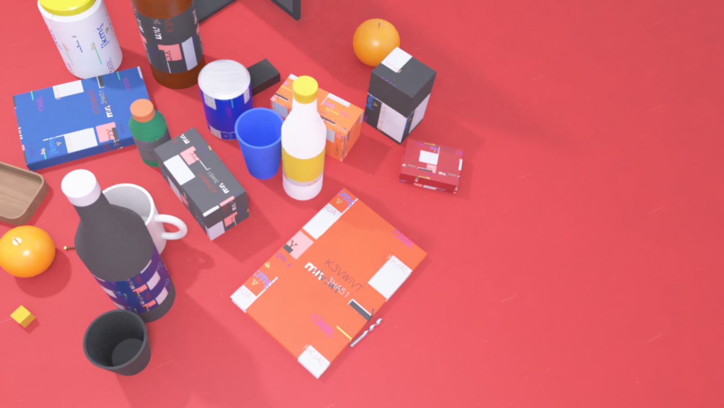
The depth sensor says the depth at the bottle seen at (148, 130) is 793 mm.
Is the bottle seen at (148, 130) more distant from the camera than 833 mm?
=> no
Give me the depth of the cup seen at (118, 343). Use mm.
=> ~734 mm
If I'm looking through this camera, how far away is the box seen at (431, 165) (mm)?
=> ~878 mm
